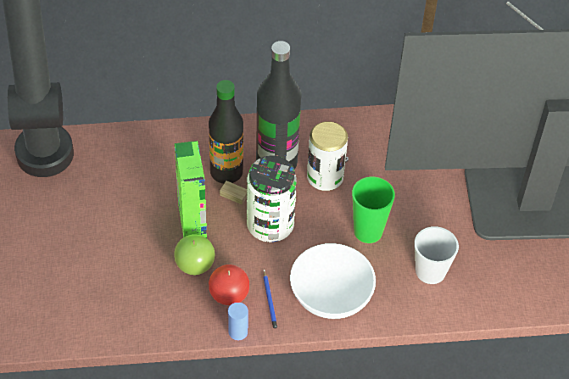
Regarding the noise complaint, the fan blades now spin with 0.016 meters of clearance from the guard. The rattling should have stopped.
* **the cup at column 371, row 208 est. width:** 0.06 meters
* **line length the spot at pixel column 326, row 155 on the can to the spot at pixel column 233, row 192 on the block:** 0.19 meters
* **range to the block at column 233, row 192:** 2.26 meters
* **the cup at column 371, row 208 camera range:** 2.21 meters
